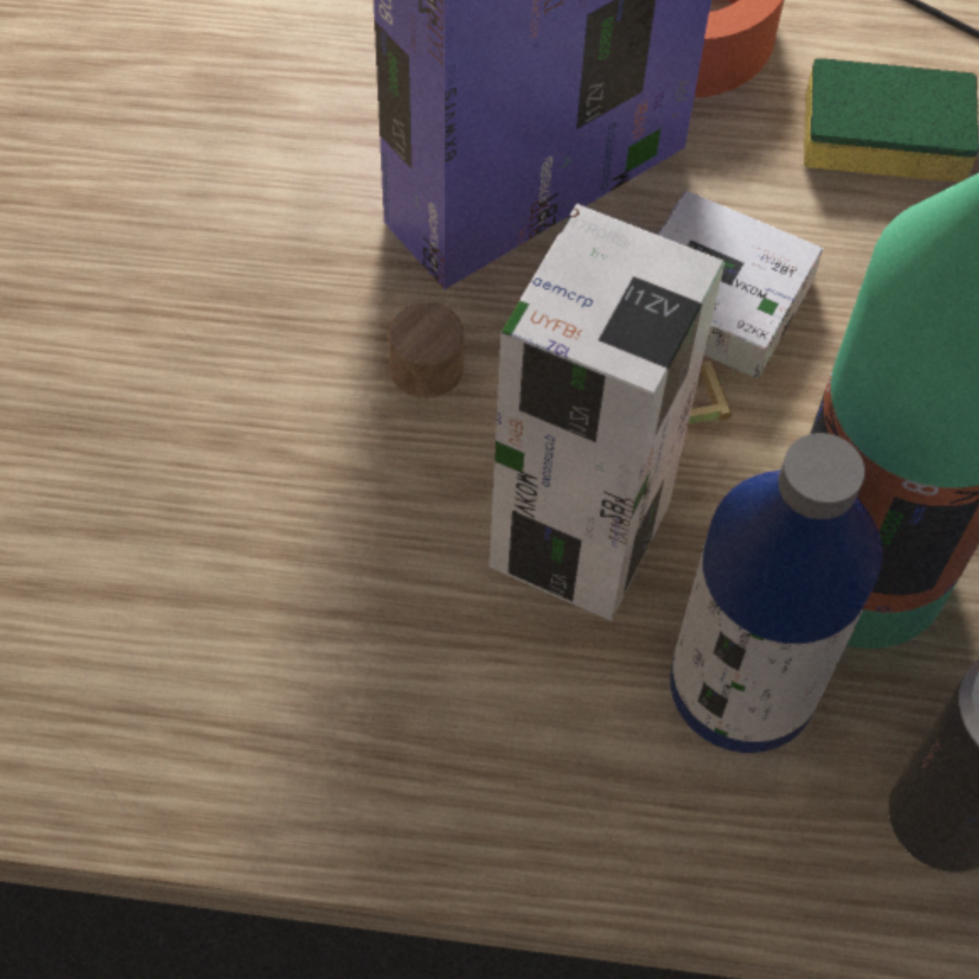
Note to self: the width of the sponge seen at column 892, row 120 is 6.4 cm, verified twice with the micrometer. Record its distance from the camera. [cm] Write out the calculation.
True size: about 6.4 cm (as stated)
Endpoints: (887, 173), (897, 66)
Size in the image = sqrt((897 - 887)^2 + (173 - 66)^2) = 107 px
Focal length: about 1730 px
Depth = focal length * true size / size in the image = 1730 * 6.4 / 107 = 103.5 cm
